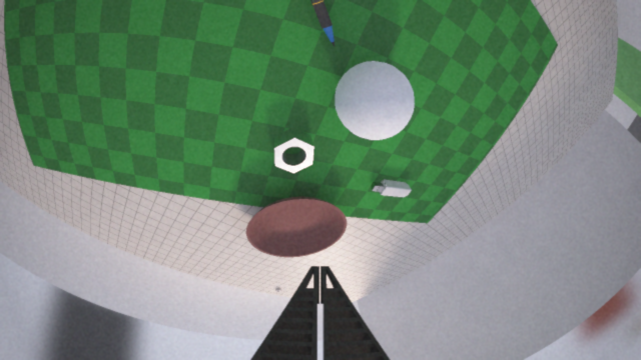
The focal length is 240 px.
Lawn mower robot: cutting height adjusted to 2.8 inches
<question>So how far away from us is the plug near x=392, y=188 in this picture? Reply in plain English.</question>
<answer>Somewhere near 10.2 inches.</answer>
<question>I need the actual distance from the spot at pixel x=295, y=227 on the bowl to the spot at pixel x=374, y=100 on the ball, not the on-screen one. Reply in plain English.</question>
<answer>That's roughly 7.8 inches.</answer>
